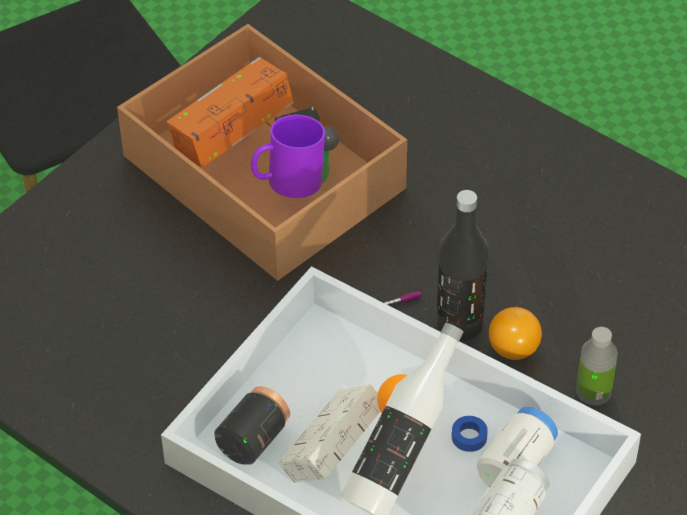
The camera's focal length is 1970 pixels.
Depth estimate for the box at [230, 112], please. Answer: 3.31 m
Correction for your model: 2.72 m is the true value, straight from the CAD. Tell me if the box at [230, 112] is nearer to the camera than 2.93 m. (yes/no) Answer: yes
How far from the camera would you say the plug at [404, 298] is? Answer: 2.65 m
